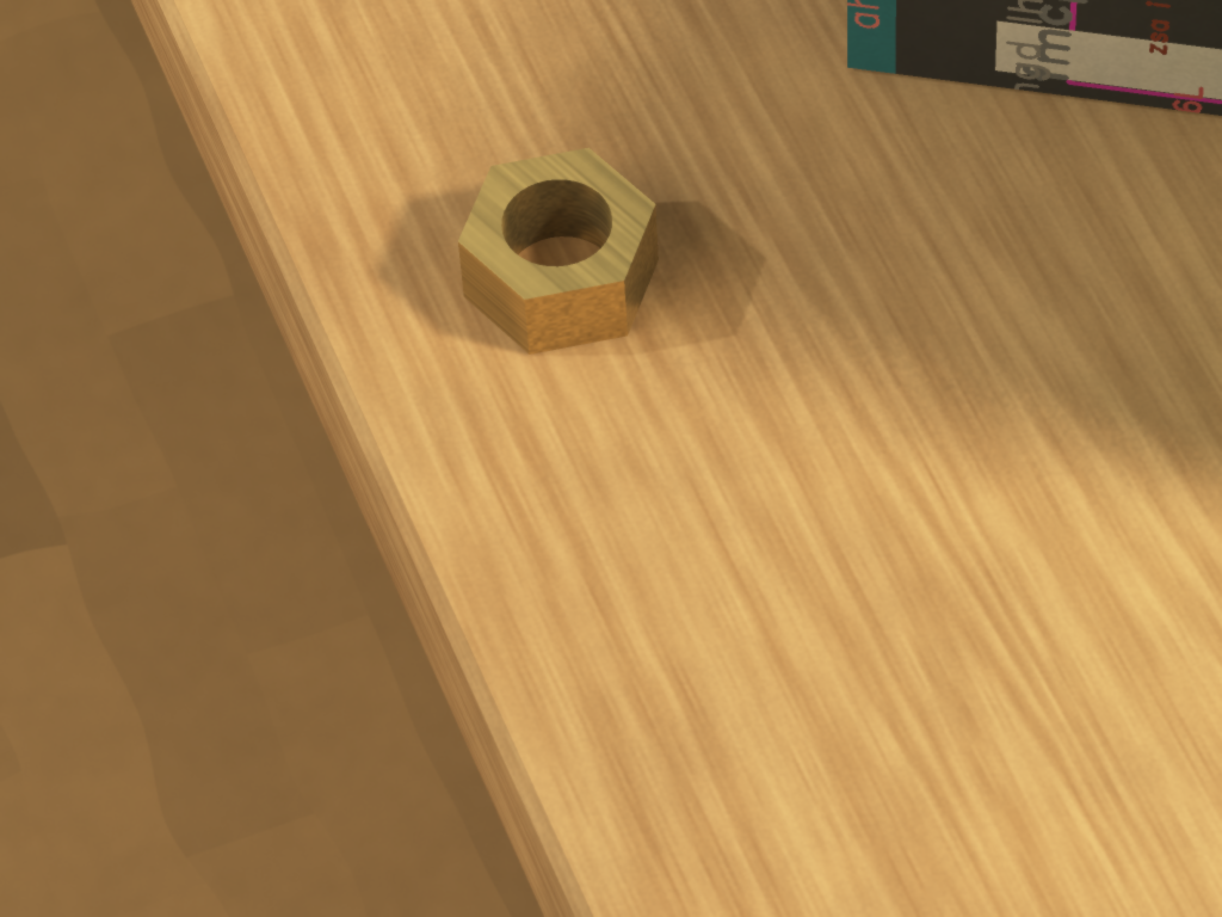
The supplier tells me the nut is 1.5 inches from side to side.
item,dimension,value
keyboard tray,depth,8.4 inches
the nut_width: 1.5 inches
